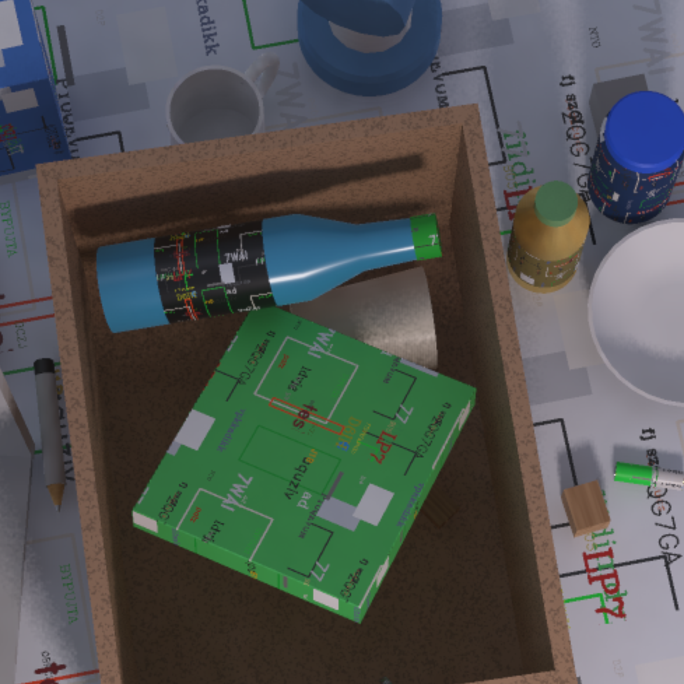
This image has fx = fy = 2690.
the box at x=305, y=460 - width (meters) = 0.17
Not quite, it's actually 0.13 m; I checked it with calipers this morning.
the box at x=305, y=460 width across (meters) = 0.13
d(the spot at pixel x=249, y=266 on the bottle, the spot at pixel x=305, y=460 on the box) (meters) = 0.11
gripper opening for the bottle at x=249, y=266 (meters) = 0.05
